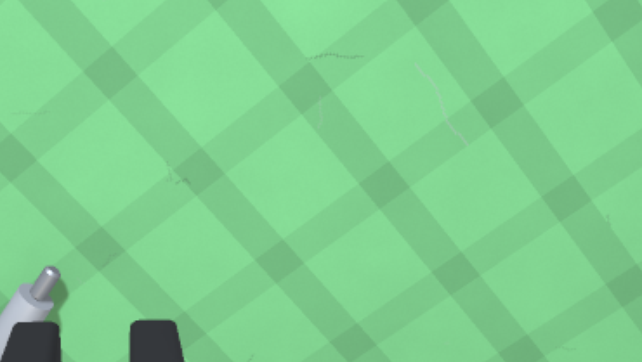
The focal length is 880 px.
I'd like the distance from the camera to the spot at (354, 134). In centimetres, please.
26.2
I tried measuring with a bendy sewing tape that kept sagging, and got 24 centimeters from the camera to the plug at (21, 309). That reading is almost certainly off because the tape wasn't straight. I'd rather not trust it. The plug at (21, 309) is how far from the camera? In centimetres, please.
25.3
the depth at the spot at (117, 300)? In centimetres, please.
27
